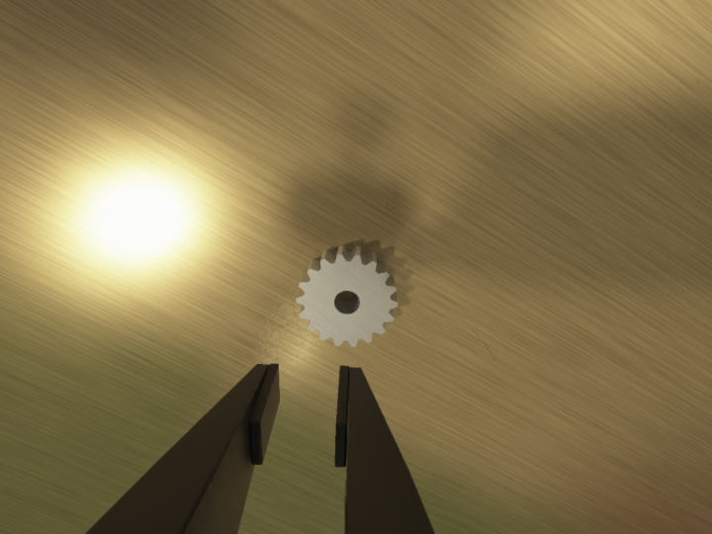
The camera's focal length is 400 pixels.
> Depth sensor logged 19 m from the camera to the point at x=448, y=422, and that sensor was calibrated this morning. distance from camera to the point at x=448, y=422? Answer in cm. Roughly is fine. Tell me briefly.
That 19 m doesn't fit this picture. I'd estimate 19 centimetres.
